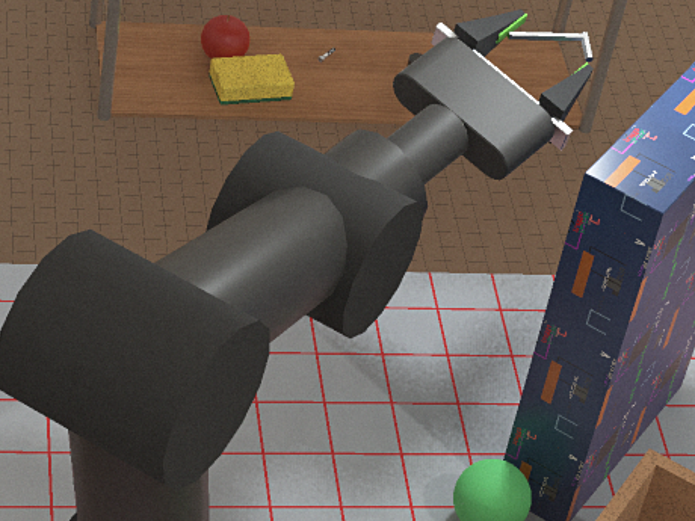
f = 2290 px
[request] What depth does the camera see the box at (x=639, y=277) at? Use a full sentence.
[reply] The range from the camera to the box at (x=639, y=277) is 57.5 in.
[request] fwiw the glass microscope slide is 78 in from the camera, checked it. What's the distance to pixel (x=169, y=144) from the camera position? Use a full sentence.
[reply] Relative to the camera, pixel (x=169, y=144) sits at a depth of 128.3 in.
